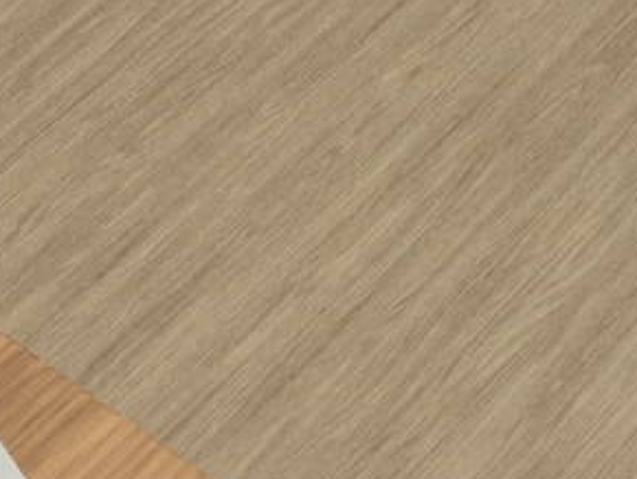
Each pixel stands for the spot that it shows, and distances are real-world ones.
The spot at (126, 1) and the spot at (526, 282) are 0.47 m apart.
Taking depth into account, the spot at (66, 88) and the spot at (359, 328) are 0.36 m apart.
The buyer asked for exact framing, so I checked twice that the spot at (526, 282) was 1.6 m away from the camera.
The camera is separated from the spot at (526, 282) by 1.6 m.
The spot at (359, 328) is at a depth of 1.56 m.
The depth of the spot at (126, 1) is 1.79 m.
